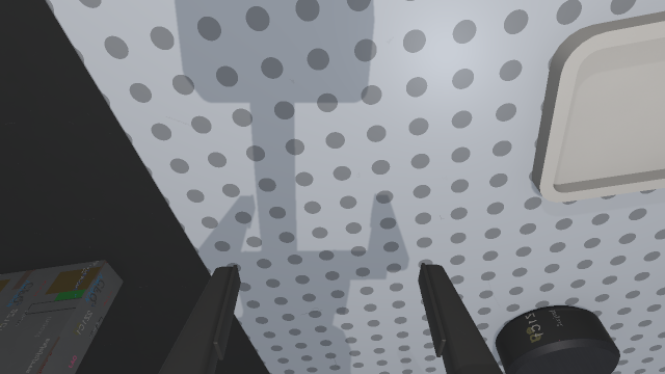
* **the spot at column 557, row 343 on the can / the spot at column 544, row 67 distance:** 21 cm.
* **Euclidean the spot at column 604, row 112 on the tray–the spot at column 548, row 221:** 8 cm.
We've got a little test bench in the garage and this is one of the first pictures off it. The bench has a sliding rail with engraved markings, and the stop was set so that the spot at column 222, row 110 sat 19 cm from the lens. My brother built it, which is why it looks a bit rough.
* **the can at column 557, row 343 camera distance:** 27 cm.
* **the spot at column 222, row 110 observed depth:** 19 cm.
